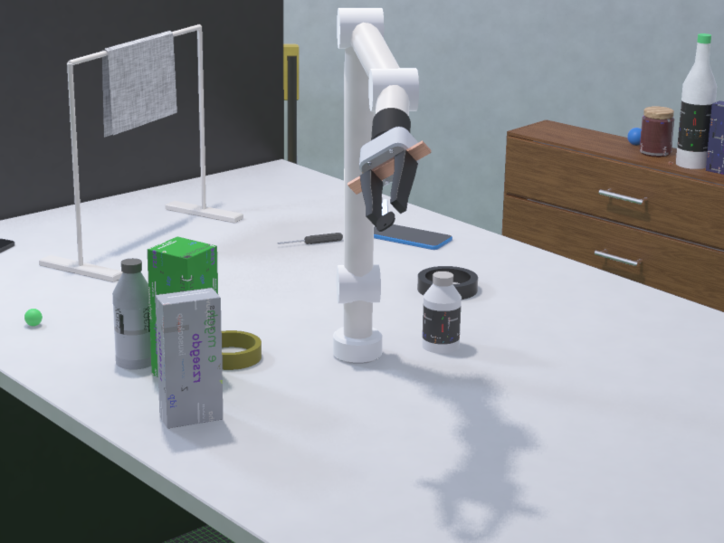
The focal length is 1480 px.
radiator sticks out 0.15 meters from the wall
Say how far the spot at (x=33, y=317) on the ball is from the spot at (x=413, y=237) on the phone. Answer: 0.74 meters
